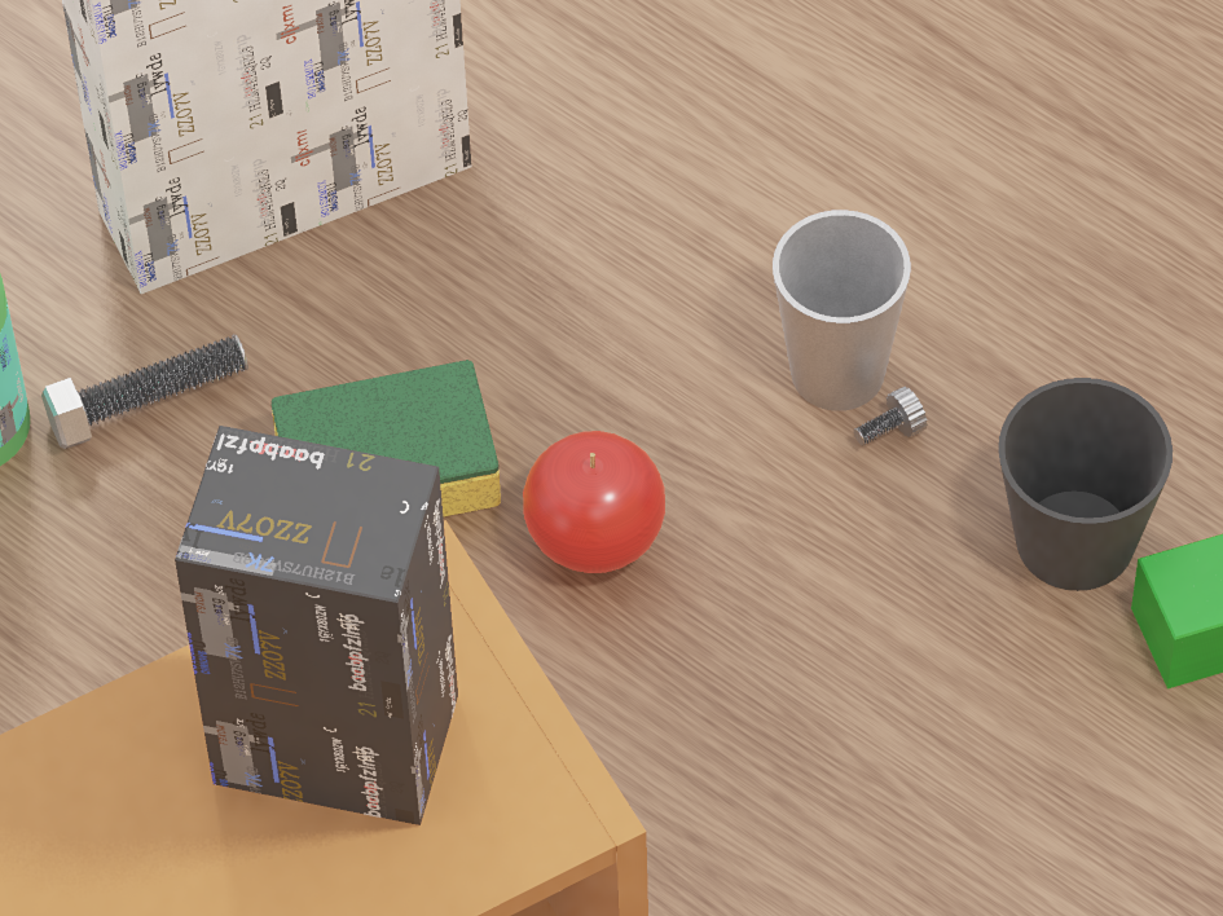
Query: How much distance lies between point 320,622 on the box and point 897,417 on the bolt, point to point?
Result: 0.64 m
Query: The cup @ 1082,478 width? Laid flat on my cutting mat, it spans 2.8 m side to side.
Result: About 0.08 m, going by the photo. Is 2.8 m a typo?
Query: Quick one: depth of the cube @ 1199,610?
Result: 2.4 m
